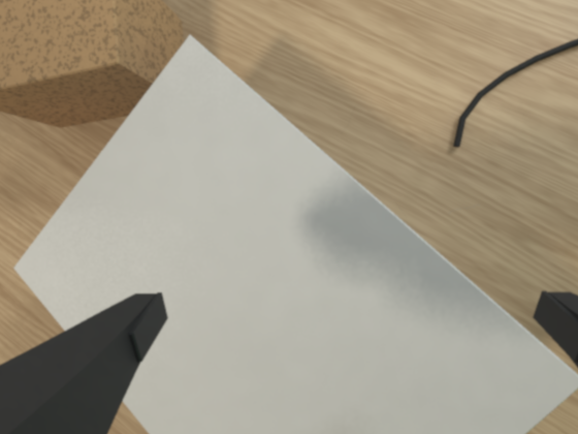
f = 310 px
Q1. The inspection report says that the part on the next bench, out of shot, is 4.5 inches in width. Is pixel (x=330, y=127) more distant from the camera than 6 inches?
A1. Yes.

